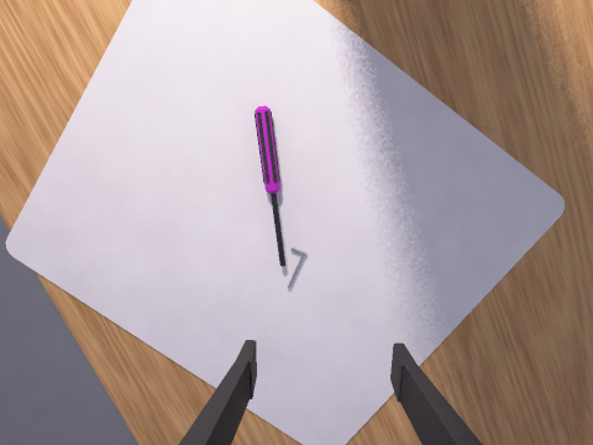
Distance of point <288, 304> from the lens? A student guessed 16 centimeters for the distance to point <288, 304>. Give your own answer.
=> 37.2 centimeters
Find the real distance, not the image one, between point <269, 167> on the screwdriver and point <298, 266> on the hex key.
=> 9.9 centimeters
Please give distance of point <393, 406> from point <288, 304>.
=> 16 centimeters
